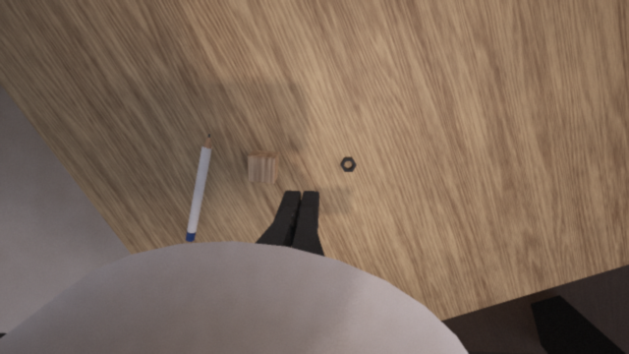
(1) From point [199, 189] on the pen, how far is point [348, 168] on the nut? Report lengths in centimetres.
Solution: 14.4
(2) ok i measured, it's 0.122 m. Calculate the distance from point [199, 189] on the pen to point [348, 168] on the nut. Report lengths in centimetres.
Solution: 12.2
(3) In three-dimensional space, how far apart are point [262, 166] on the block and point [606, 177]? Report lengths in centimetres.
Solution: 27
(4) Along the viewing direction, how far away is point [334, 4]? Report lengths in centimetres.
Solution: 18
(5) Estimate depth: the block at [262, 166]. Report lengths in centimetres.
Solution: 19.7
